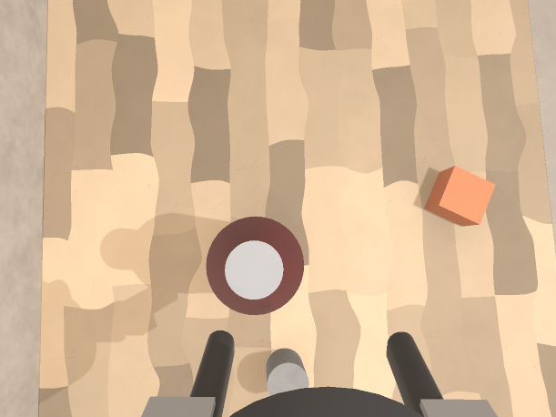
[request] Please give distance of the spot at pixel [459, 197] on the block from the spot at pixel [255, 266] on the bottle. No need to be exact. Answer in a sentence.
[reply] The distance from the spot at pixel [459, 197] on the block to the spot at pixel [255, 266] on the bottle is 24 cm.
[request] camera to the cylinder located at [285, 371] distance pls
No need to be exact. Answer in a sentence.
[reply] The cylinder located at [285, 371] has a depth from the camera of 31 cm.
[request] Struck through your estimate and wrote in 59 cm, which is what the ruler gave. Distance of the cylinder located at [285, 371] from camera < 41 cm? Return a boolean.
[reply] False
